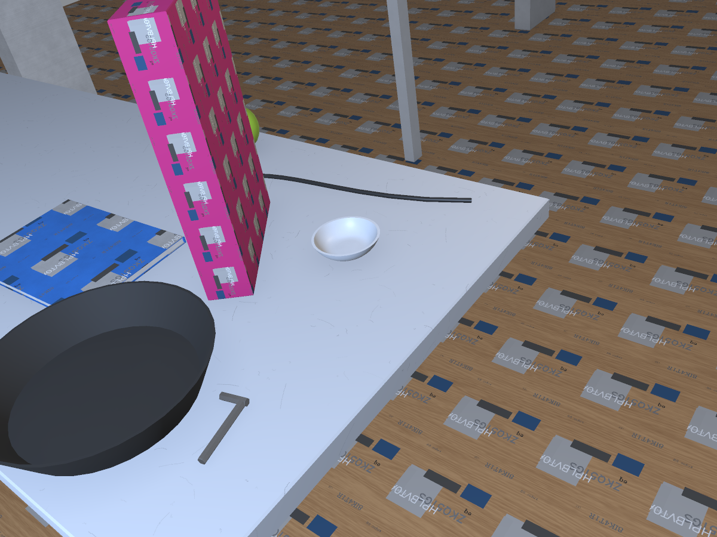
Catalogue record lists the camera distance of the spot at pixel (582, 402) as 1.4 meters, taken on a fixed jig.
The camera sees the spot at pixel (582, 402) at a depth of 1.4 meters.
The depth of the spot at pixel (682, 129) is 2.233 meters.
